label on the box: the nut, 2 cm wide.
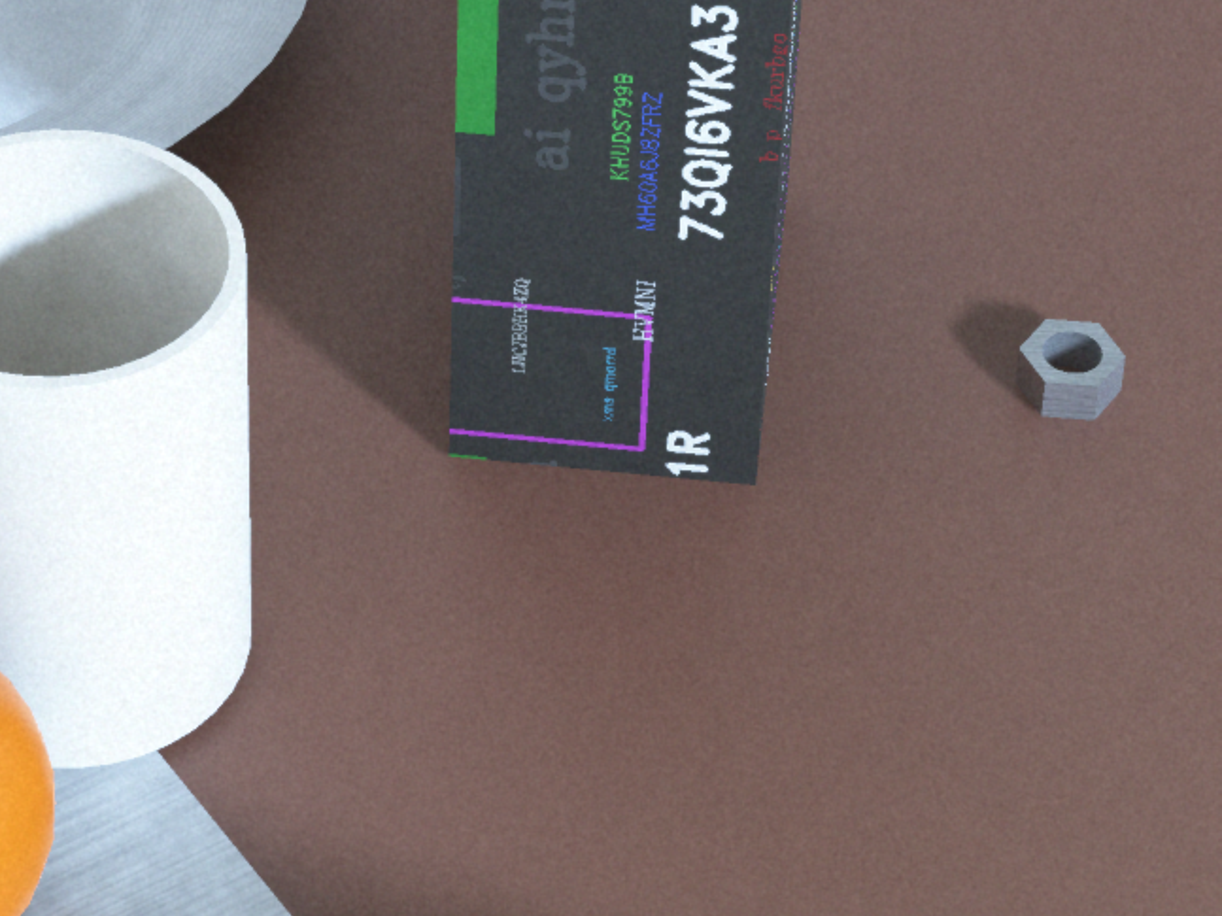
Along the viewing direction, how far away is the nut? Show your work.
True span = 2.0 cm (your figure)
Opposite edges: (1018, 365), (1121, 373)
Span in pixels = sqrt((1121 - 1018)^2 + (373 - 365)^2) = 103 px
Focal length ≈ 5210 px
Distance = focal length * true span / span in pixels = 5210 * 2.0 / 103 = 101.2 cm
